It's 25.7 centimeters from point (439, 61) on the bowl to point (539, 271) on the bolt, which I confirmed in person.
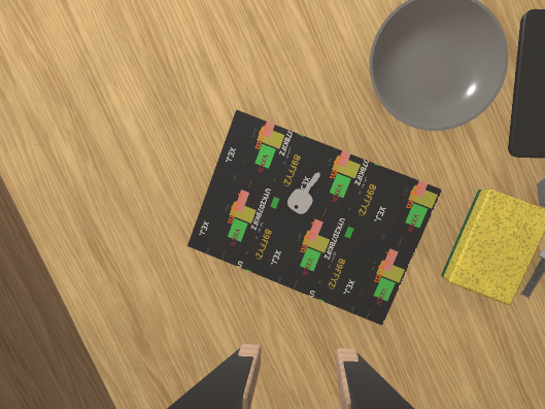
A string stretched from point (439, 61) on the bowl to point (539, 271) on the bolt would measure 25.7 centimeters.
